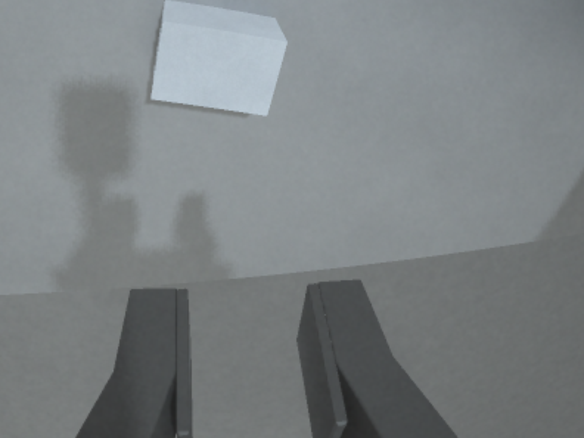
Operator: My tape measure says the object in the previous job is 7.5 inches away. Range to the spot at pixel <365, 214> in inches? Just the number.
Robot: 13.3
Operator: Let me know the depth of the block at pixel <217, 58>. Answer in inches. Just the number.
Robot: 8.6
